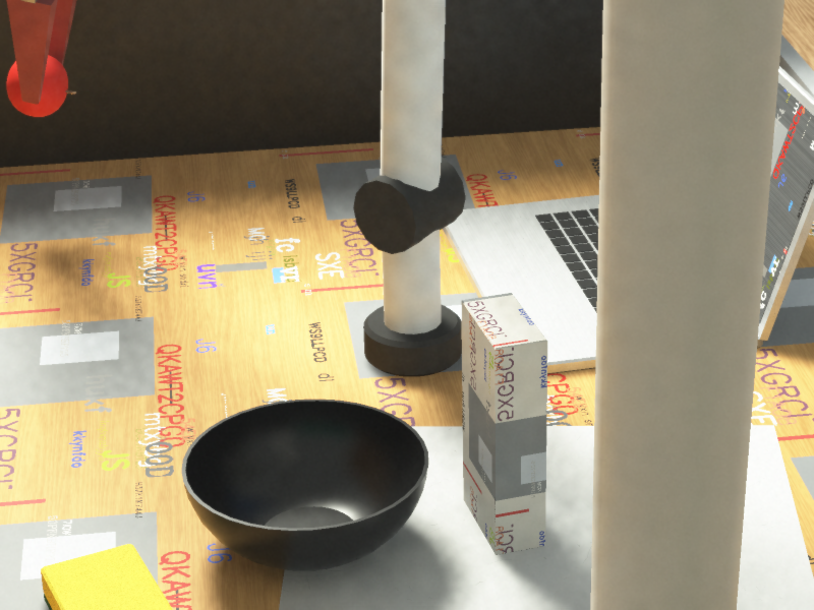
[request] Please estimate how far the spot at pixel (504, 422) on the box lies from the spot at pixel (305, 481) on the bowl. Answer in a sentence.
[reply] That's roughly 0.2 m.
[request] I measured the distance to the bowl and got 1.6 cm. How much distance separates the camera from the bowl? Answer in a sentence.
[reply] 1.6 cm can't be right. It looks like about 1.6 m.
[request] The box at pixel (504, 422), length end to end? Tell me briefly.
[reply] Roughly 0.2 m at its longest.
